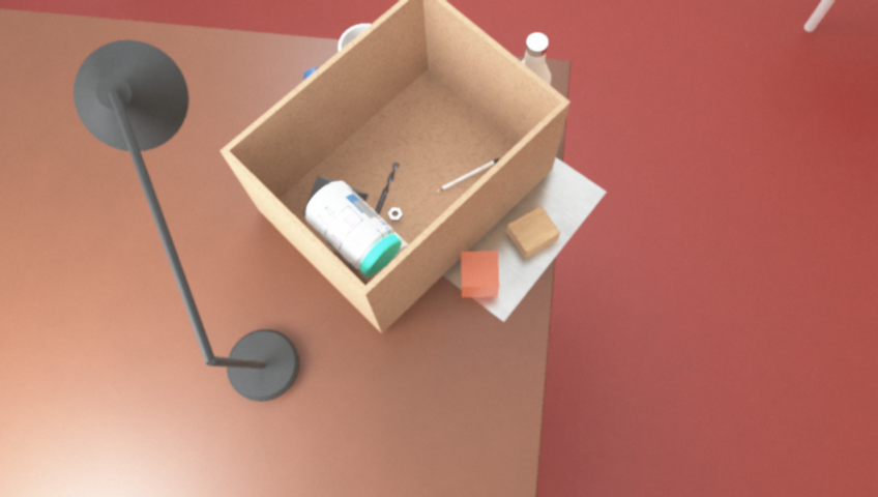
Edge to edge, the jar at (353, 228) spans 7.2cm.
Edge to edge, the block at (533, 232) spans 6.9cm.
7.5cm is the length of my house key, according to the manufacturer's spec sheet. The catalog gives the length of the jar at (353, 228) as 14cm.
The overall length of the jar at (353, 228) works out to 14cm.
